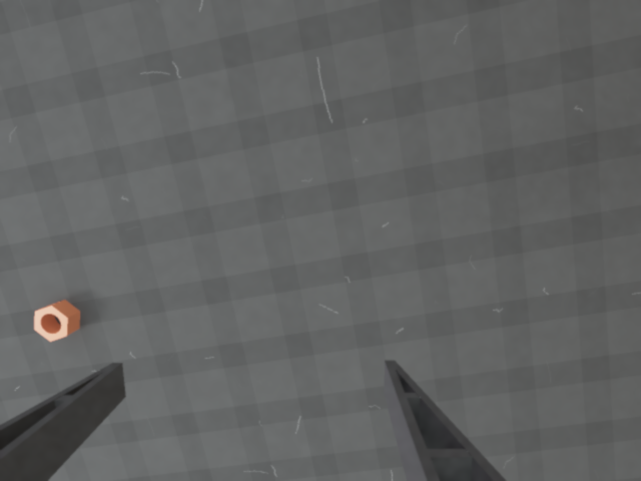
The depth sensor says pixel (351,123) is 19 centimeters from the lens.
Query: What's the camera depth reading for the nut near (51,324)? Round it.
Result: approx. 22 centimeters
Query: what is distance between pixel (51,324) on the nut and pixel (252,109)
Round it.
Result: approx. 18 centimeters
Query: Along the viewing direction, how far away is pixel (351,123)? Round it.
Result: 19 centimeters
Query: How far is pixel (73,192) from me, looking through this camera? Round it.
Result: approx. 21 centimeters
